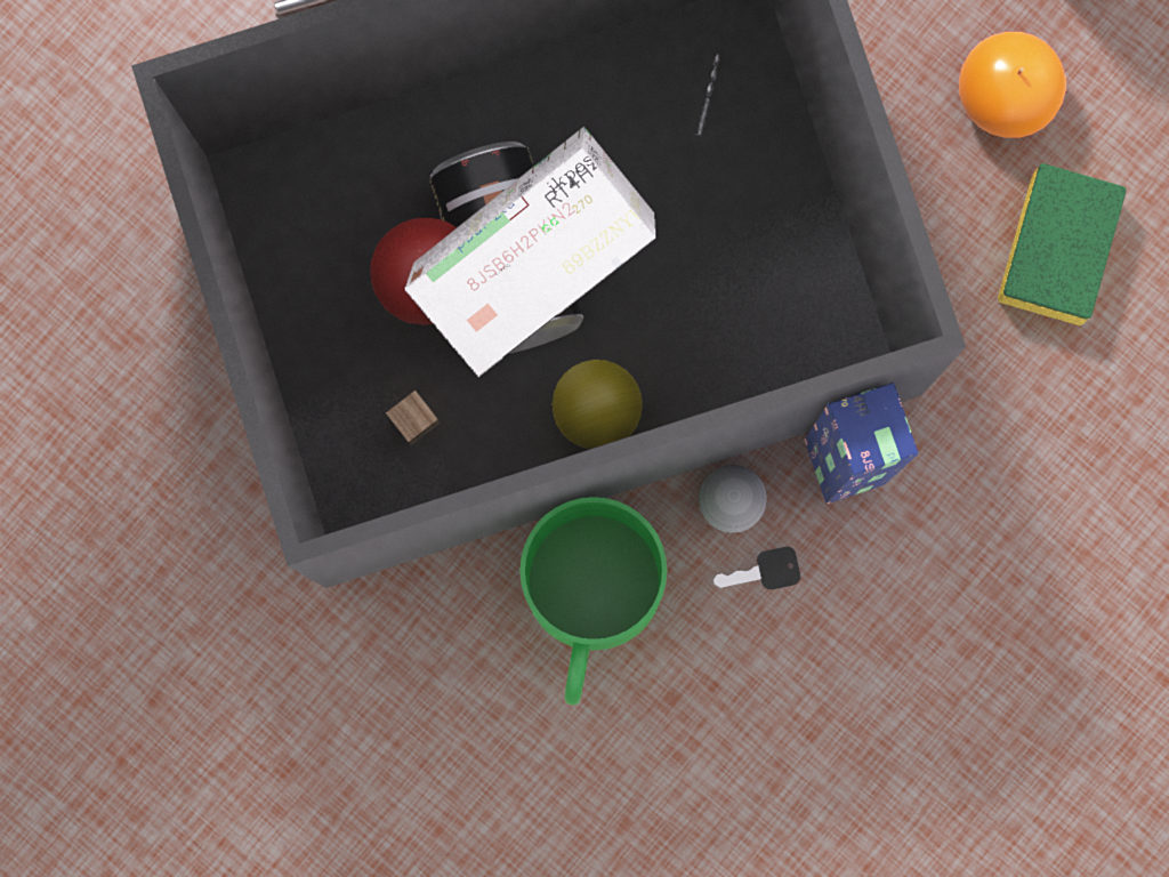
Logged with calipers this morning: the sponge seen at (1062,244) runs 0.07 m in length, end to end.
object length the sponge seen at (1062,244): 0.07 m
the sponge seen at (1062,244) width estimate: 0.05 m
